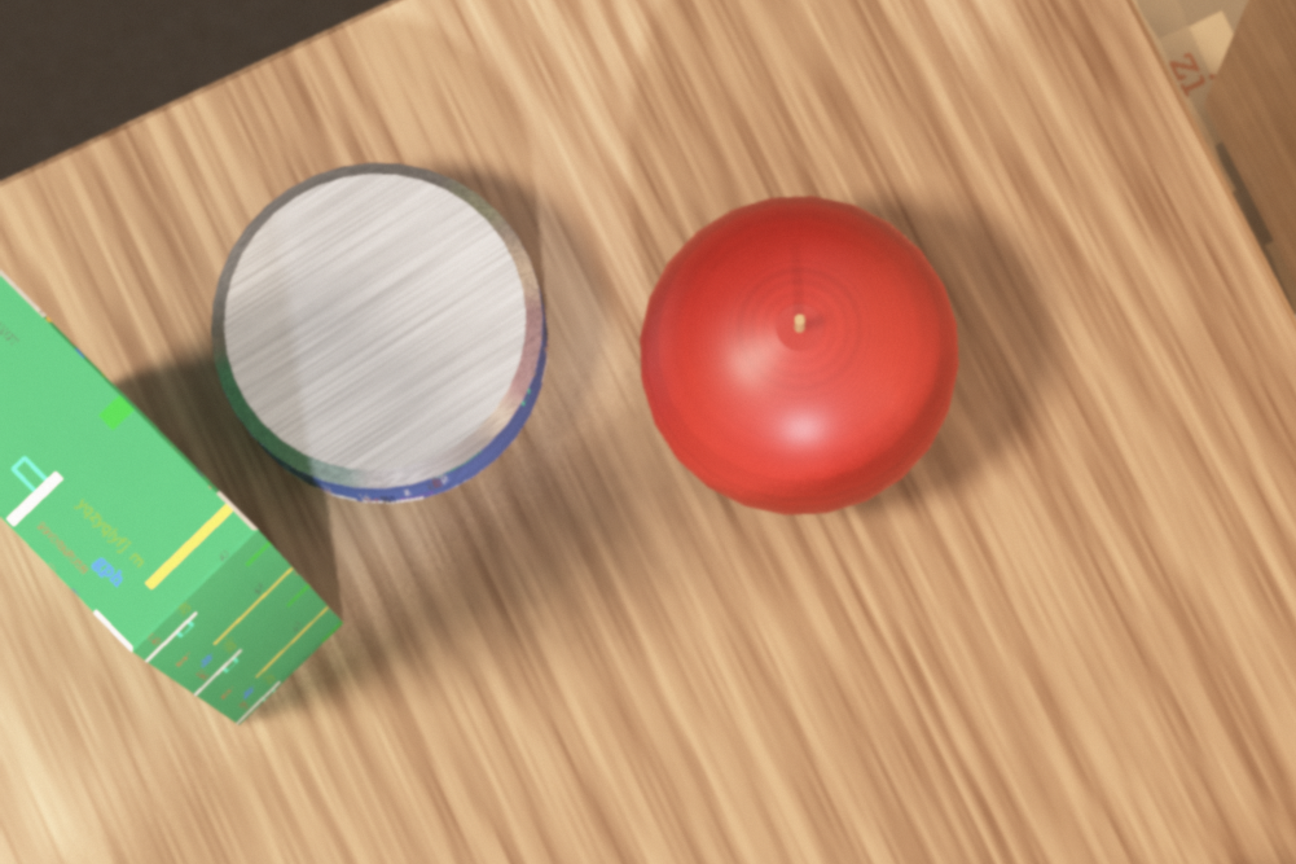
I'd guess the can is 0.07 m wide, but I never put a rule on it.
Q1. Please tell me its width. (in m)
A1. 0.084

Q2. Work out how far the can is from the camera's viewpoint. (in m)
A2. 1.031

